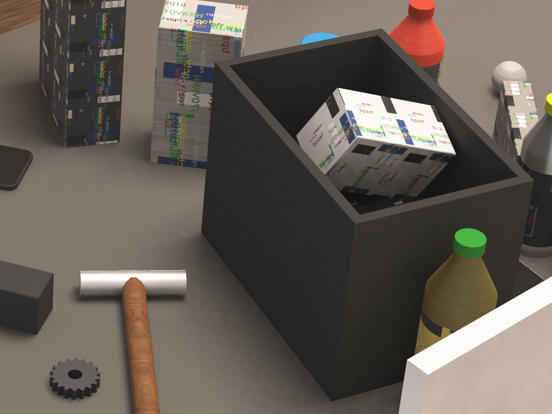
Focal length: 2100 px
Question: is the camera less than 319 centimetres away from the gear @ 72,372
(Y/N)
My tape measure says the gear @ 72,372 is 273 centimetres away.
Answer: Y

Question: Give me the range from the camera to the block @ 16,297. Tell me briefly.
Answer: Depth: 277 centimetres.

